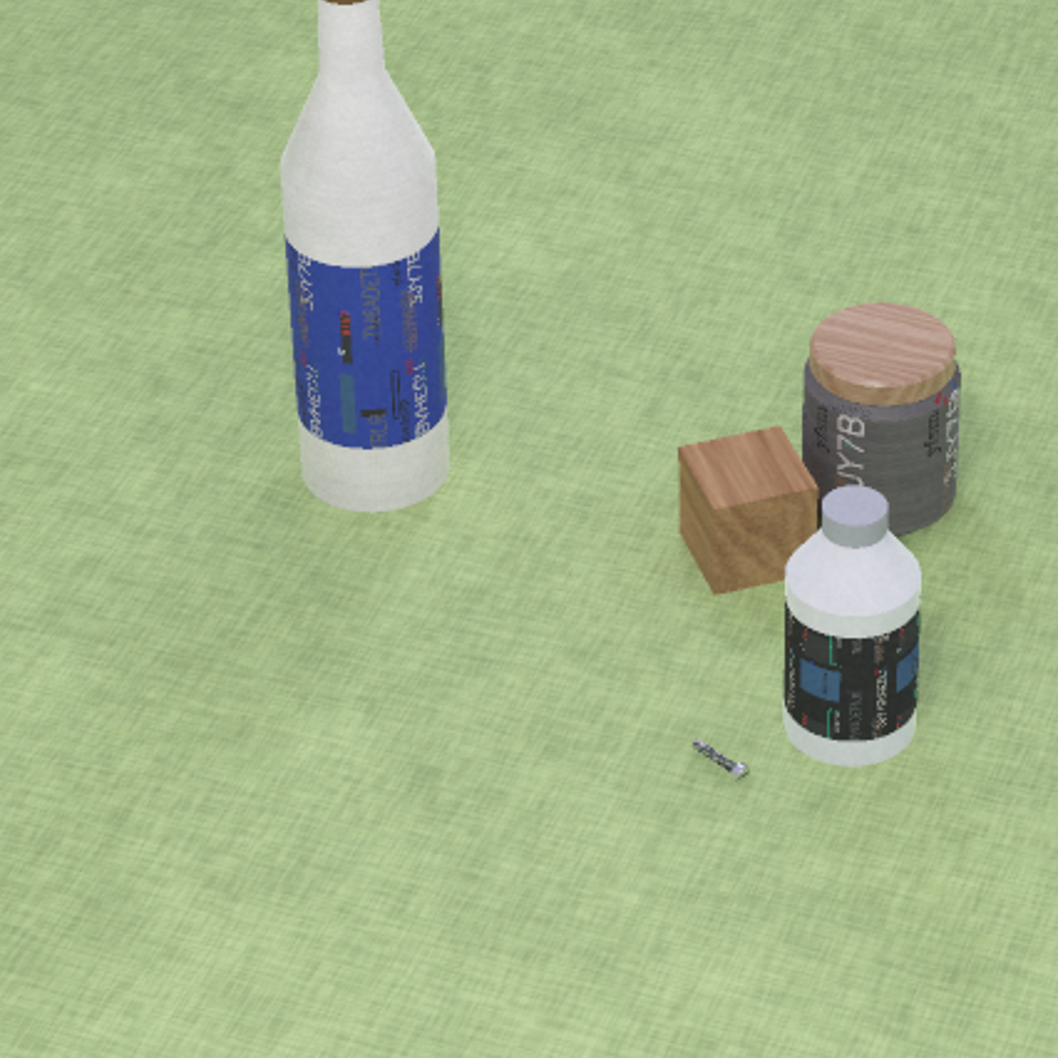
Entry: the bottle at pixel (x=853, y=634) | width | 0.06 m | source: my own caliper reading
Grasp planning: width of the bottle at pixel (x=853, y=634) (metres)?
0.06

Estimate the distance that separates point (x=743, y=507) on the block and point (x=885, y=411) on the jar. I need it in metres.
0.08

